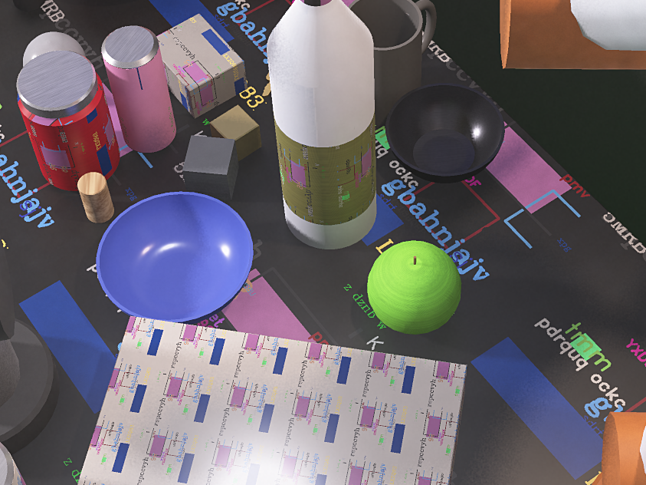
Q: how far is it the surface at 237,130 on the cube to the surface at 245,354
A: around 26.3 cm
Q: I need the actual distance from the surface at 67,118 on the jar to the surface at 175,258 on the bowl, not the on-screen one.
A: around 16.2 cm
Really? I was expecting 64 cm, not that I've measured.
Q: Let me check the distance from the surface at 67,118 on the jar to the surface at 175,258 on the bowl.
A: around 16.2 cm
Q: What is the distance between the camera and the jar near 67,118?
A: around 127.3 cm
